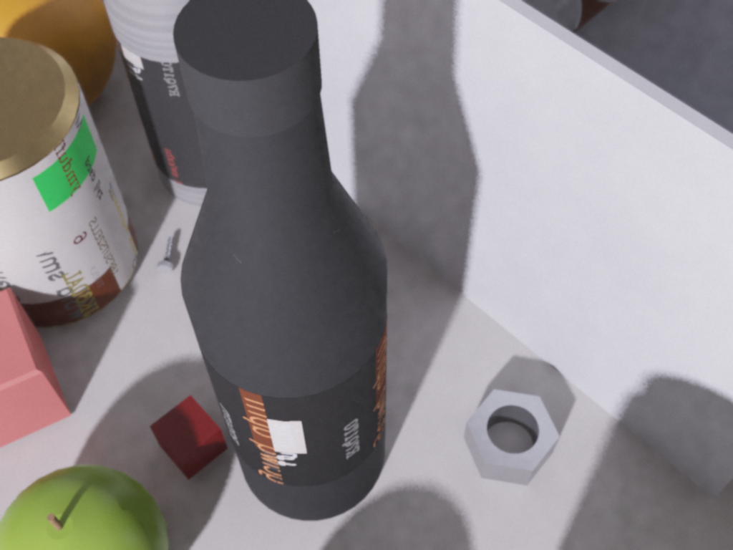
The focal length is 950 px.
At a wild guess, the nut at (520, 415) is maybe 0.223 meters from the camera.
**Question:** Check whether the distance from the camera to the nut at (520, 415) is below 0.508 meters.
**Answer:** yes

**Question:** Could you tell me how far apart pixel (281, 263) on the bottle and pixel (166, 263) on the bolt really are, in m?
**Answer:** 0.207 meters

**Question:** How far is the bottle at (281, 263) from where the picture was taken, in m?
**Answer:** 0.238 meters

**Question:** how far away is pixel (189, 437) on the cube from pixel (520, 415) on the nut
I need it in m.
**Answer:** 0.134 meters

